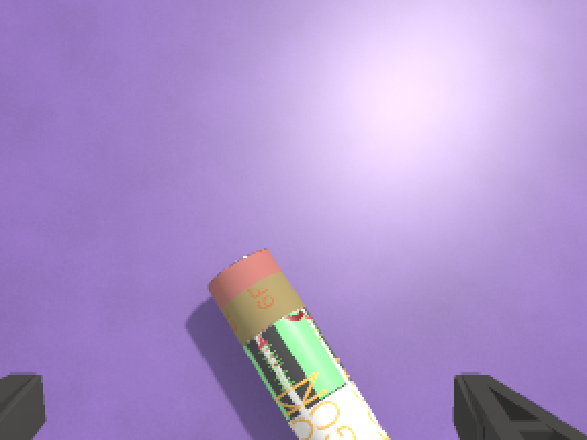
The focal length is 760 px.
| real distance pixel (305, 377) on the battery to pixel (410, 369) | 1.7 inches |
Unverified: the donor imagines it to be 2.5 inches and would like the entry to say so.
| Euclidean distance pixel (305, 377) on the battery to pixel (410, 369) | 1.7 inches |
